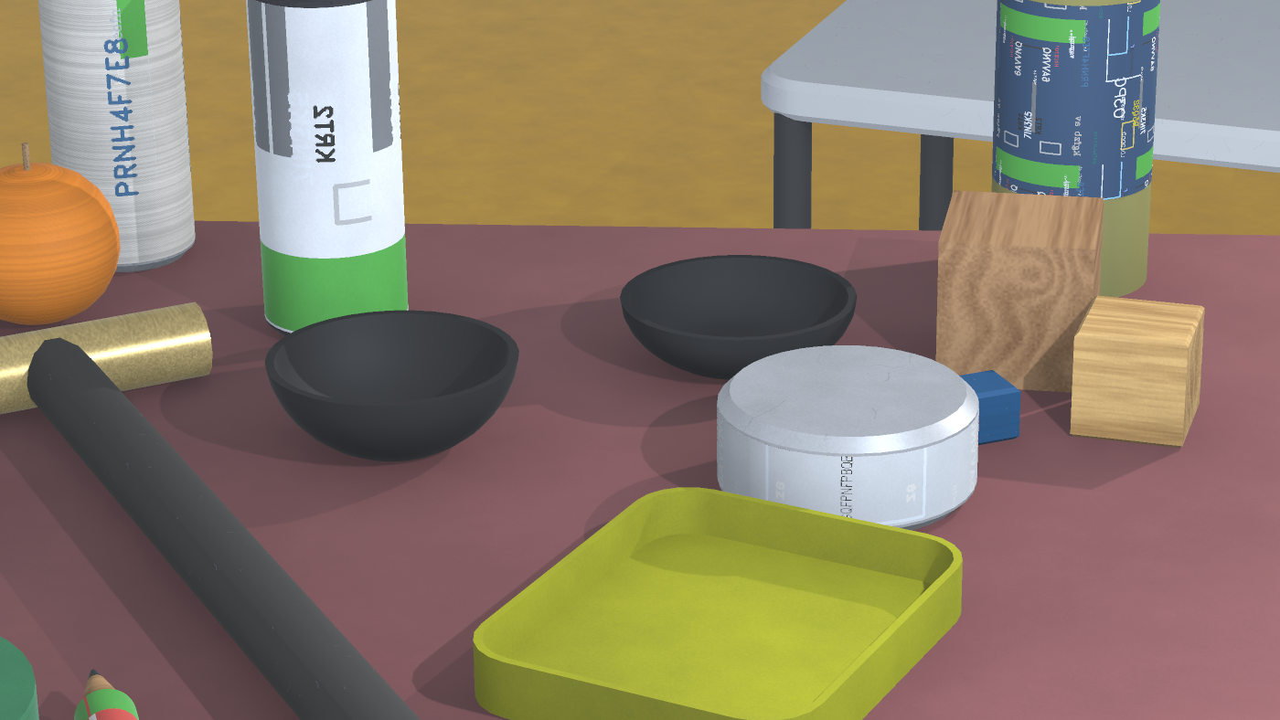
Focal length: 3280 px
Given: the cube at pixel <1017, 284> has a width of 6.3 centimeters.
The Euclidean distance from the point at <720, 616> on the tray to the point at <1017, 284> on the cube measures 24 centimeters.
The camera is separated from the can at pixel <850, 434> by 116 centimeters.
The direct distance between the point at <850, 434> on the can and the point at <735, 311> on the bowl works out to 20.6 centimeters.
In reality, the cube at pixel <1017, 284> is 6.3 centimeters wide.
